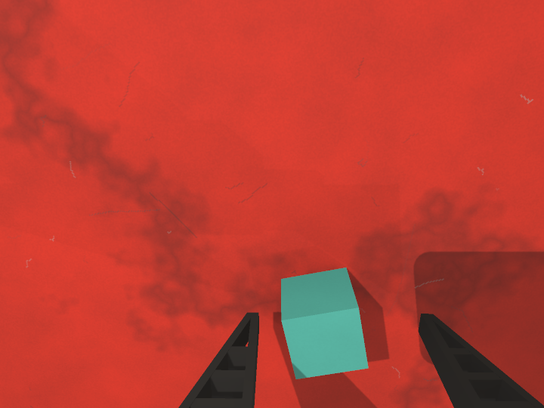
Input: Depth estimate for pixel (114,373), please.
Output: 192 mm
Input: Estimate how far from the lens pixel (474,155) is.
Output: 151 mm
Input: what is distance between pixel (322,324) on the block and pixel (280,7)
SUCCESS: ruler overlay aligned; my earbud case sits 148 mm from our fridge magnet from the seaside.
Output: 111 mm
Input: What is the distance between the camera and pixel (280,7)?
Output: 134 mm
